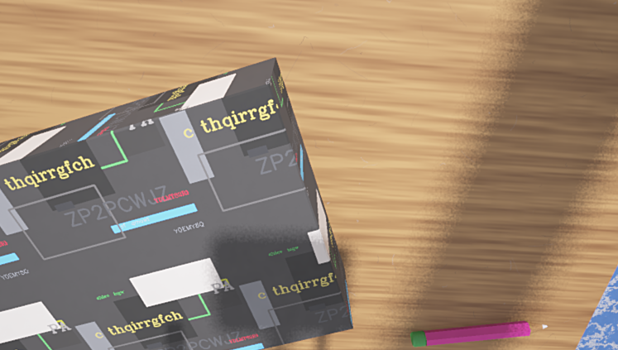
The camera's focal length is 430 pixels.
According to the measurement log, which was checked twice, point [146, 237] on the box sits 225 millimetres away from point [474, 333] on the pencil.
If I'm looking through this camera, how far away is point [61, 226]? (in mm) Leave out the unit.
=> 198
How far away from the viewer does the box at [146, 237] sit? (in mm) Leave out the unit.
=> 202
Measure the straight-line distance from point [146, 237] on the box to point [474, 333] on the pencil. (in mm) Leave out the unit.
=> 225
